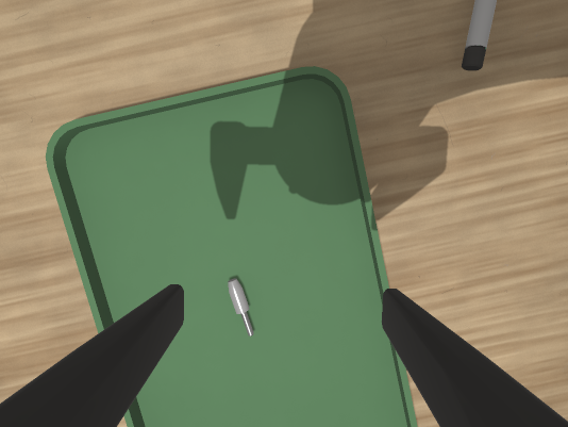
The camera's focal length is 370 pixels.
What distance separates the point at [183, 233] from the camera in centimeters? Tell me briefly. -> 25 cm or so.
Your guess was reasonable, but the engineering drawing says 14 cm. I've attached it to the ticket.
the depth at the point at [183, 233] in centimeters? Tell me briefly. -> 14 cm, going by the figure you gave.
